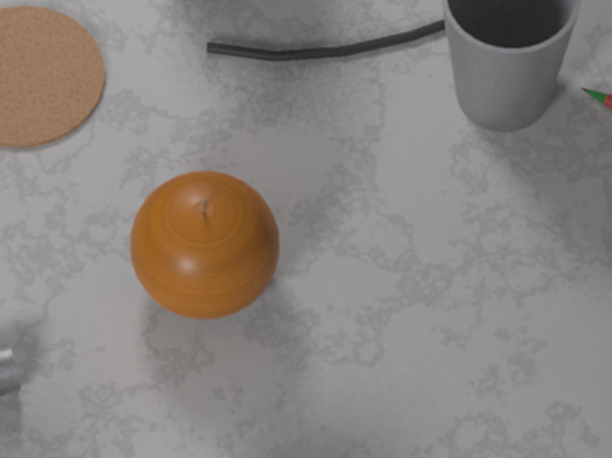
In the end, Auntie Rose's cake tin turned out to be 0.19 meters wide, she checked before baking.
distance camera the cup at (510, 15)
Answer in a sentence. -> Relative to the camera, the cup at (510, 15) sits at a depth of 2.15 meters.
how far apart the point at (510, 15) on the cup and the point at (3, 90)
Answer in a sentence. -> In the real scene, the point at (510, 15) on the cup and the point at (3, 90) are separated by 0.29 meters, point to point.
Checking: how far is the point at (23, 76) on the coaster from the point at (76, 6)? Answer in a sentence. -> Measured point to point, the point at (23, 76) on the coaster and the point at (76, 6) are 0.06 meters apart.
